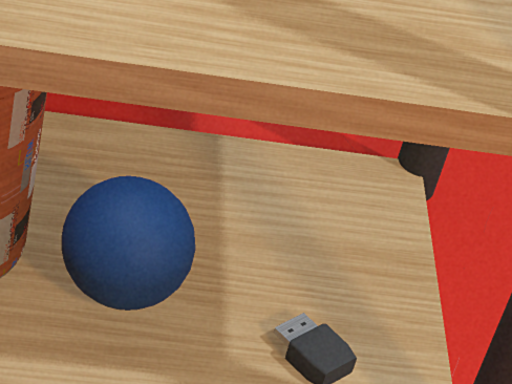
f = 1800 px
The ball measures 4.4 centimeters across.
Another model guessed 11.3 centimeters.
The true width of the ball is 4.4 centimeters.
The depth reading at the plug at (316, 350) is 61.8 centimeters.
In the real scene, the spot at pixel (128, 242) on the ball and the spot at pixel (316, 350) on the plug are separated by 7.6 centimeters, point to point.
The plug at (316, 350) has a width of 1.9 centimeters.
